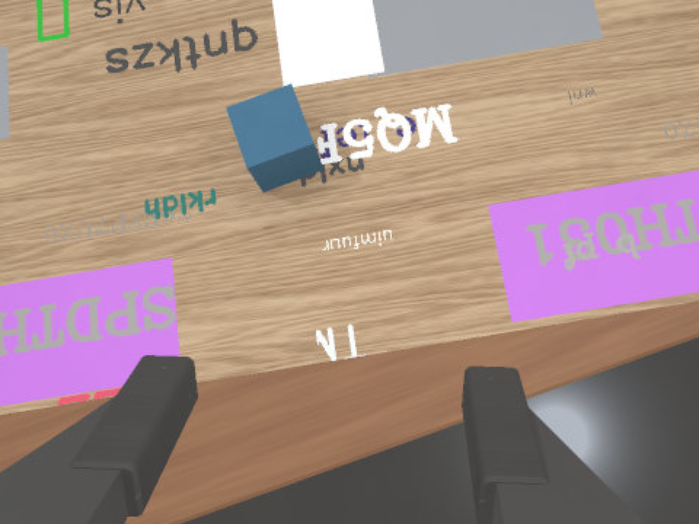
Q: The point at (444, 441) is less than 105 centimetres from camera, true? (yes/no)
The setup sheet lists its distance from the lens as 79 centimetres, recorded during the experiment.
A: yes
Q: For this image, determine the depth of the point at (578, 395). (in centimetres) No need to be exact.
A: approximately 79 centimetres
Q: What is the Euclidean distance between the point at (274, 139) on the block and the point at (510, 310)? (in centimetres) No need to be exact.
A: approximately 13 centimetres
